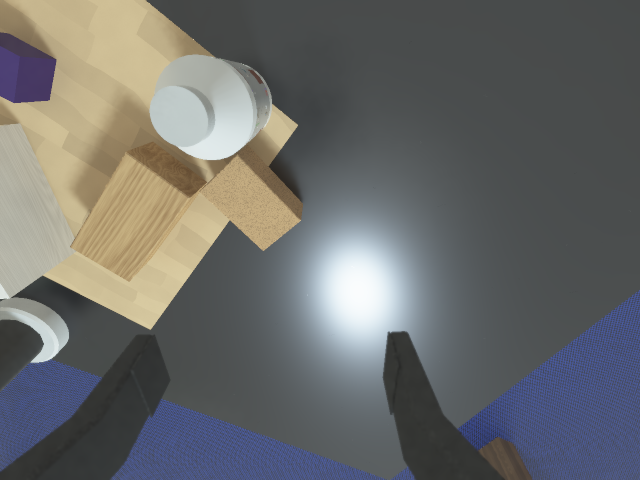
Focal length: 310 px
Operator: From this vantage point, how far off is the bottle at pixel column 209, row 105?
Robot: 6.7 inches
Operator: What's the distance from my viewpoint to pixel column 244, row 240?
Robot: 13.7 inches
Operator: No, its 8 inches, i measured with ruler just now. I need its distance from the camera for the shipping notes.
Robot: 8 inches
